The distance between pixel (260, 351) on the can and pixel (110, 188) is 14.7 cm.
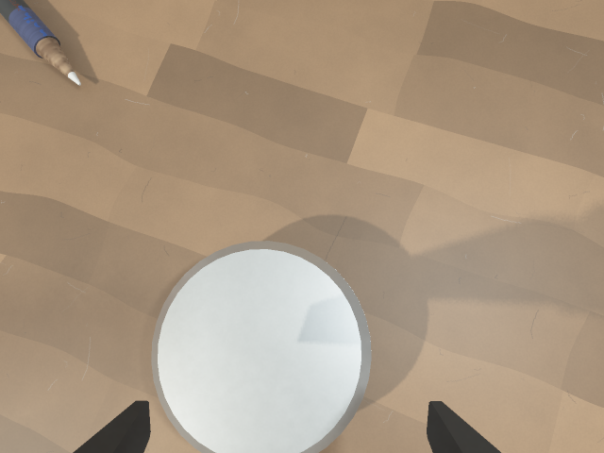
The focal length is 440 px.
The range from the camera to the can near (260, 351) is 20.9 cm.
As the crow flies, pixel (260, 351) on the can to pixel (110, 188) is 14.7 cm.
